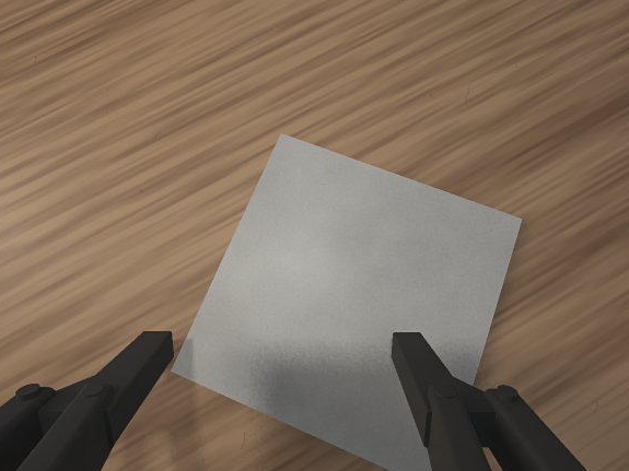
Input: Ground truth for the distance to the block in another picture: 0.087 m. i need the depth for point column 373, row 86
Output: Around 0.162 m
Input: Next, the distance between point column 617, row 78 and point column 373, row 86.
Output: Around 0.106 m
